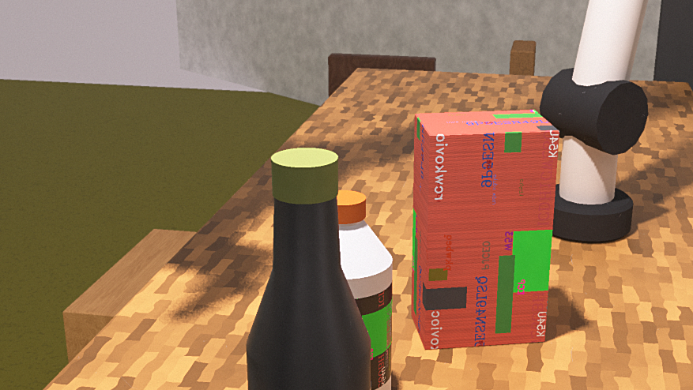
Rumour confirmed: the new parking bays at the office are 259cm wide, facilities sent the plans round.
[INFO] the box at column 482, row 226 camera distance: 73cm
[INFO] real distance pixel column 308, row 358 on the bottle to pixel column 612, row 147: 56cm
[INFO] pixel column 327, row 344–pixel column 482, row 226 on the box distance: 30cm
